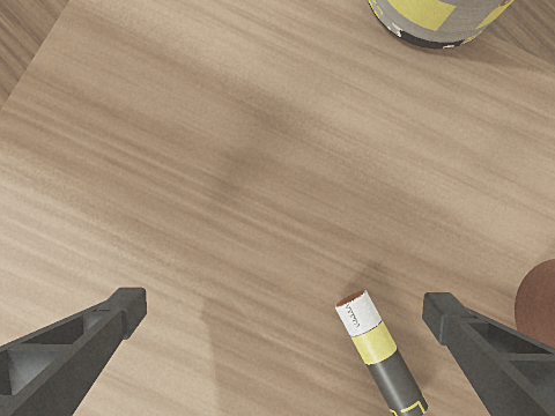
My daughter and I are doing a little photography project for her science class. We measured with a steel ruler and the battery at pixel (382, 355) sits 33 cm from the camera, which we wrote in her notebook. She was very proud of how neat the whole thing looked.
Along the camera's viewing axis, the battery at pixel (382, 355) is 33 cm out.
